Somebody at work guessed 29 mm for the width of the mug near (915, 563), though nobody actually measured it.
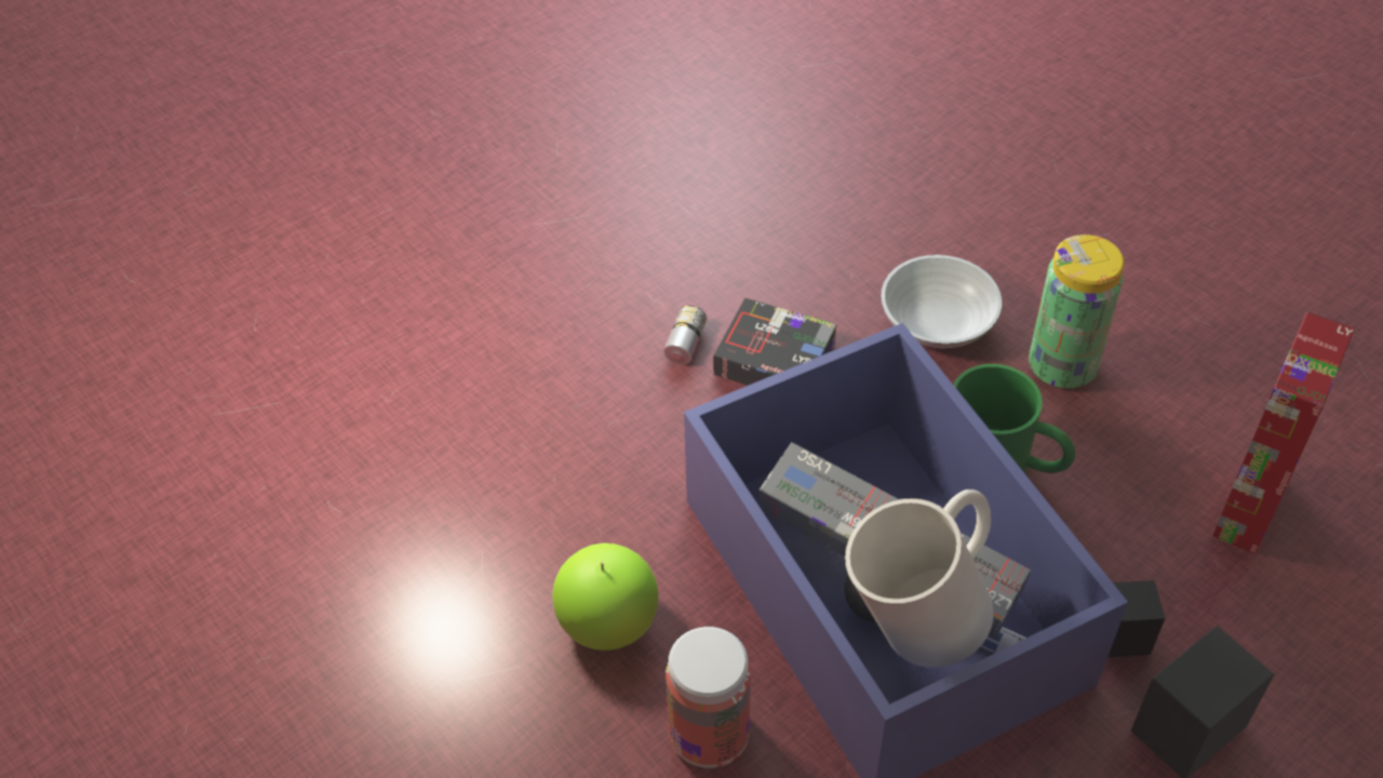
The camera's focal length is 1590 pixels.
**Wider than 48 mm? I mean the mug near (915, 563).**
yep

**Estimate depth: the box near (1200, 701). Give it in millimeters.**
1118

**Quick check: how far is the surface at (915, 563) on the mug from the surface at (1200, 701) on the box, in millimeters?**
220

